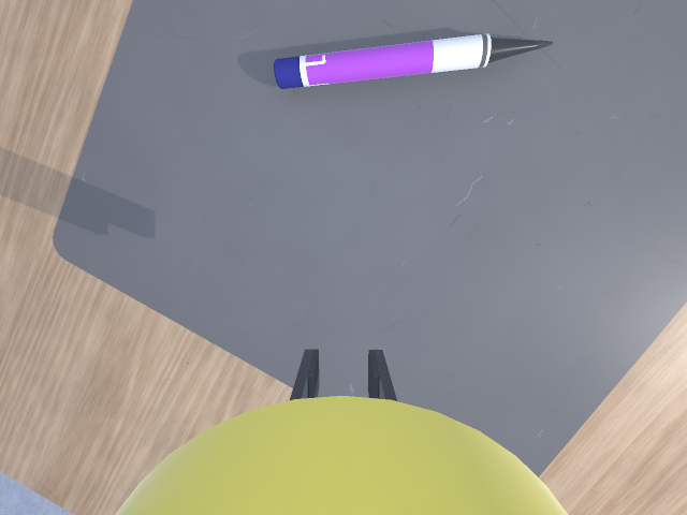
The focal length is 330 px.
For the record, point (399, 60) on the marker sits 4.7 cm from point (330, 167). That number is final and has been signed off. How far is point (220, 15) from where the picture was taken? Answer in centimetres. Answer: 13.3 cm
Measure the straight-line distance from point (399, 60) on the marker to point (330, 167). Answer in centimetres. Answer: 4.7 cm
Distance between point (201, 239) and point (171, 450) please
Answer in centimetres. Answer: 11.6 cm
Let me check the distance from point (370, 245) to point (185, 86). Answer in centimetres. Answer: 10.4 cm
